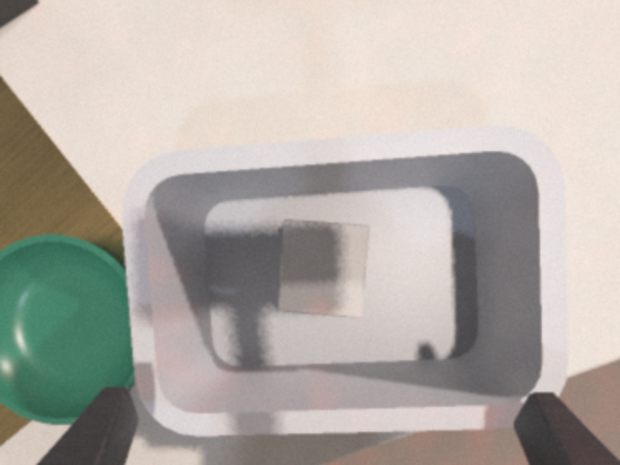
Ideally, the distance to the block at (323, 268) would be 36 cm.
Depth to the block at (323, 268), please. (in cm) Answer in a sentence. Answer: I'd say 16.9 cm.
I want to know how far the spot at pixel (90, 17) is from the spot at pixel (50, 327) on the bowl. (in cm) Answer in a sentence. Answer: I'd say 14 cm.
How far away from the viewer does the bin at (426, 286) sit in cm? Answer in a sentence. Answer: That's 19.9 cm.
